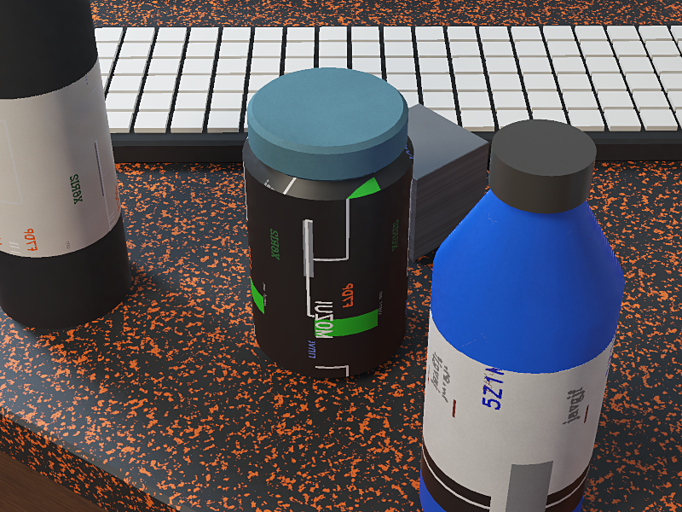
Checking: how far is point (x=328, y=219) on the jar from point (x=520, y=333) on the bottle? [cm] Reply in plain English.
Roughly 10.4 cm.
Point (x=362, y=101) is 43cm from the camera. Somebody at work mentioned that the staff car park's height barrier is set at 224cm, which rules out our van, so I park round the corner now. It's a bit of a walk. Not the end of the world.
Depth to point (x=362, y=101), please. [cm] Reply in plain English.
43 cm from the camera.
